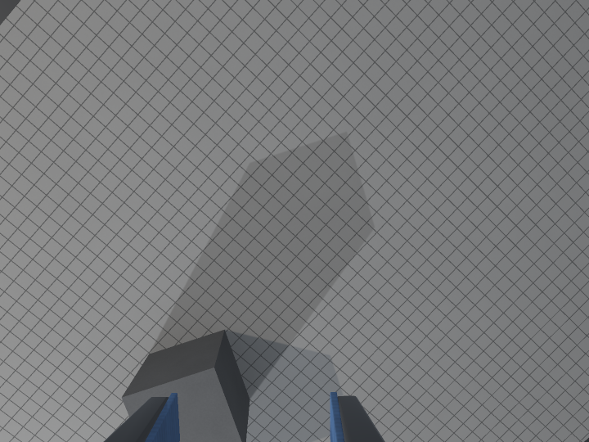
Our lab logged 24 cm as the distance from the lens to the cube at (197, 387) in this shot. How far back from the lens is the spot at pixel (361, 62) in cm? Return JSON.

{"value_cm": 27.2}

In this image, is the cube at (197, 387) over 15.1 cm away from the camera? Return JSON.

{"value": true}

